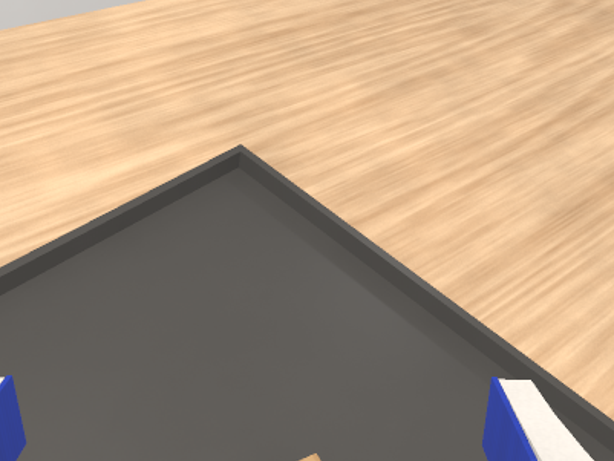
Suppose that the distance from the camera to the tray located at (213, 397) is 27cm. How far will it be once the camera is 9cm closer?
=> 18cm
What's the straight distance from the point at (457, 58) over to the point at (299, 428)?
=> About 35cm
